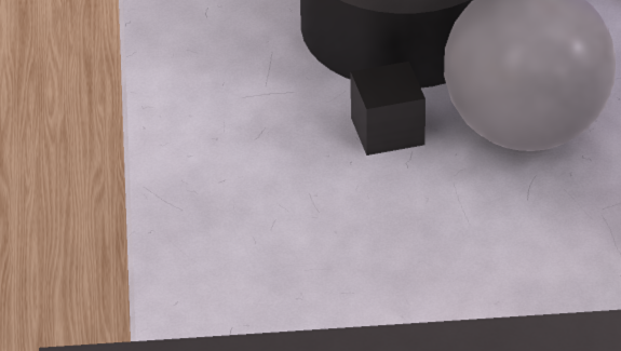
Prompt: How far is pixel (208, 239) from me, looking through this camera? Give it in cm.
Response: 103.7 centimetres

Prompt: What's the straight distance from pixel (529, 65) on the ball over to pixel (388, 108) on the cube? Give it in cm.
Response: 6.5 centimetres

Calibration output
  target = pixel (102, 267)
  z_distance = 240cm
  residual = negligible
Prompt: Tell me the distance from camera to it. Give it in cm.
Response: 240 centimetres

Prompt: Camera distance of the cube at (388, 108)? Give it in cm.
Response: 108.7 centimetres

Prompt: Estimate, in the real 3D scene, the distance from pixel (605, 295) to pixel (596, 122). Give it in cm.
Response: 10.4 centimetres

